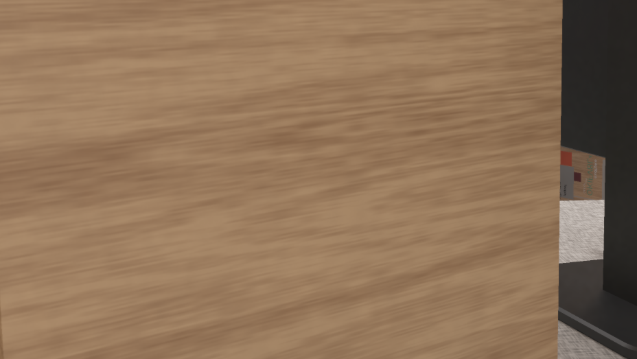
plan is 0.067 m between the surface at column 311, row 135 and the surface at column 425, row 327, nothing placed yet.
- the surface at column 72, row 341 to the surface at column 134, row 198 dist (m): 0.061
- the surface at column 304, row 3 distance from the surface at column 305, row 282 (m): 0.128
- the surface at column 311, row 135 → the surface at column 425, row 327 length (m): 0.13
